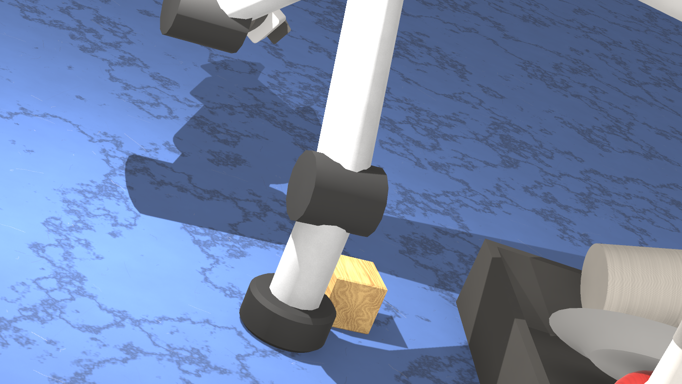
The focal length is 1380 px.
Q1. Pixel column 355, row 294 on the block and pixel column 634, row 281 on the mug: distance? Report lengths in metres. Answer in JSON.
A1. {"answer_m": 0.28}

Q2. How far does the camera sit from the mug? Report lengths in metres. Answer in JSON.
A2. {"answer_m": 1.31}

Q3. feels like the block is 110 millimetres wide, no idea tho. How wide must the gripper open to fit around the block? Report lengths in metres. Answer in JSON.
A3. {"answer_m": 0.05}

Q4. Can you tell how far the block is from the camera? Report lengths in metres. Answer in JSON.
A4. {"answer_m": 1.23}

